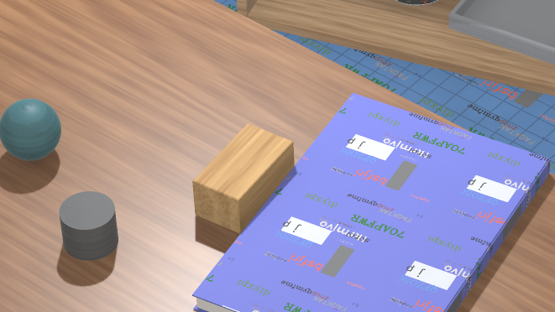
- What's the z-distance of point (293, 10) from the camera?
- About 2.97 metres.
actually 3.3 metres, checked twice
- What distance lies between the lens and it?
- 3.3 metres.
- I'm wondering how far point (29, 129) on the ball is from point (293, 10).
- About 1.62 metres.
